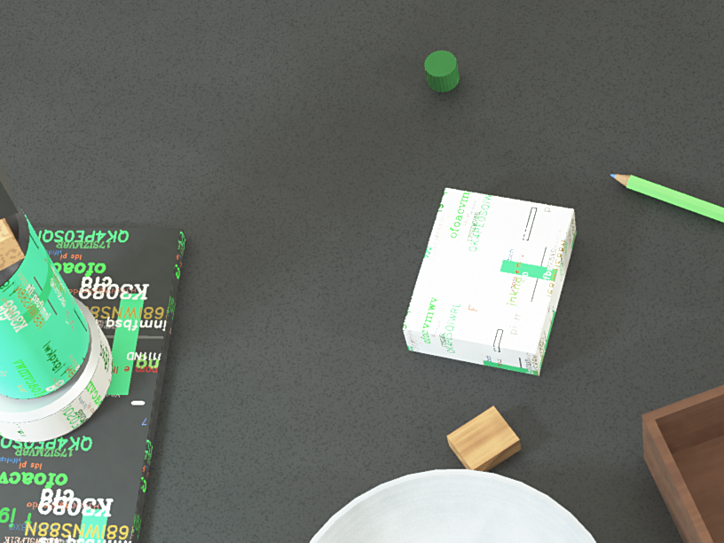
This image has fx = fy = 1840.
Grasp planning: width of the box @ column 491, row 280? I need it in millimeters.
Something like 78 mm.
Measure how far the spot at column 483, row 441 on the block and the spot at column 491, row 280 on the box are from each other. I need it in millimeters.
That's roughly 91 mm.
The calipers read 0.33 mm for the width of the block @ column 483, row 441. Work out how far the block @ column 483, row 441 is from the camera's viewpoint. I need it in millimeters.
993 mm or so.
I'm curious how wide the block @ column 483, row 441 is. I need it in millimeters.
I think there's been a mix-up: it looks like 32 mm, not 0.33 mm.
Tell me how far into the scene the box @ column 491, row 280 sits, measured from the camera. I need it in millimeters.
Roughly 1025 mm.
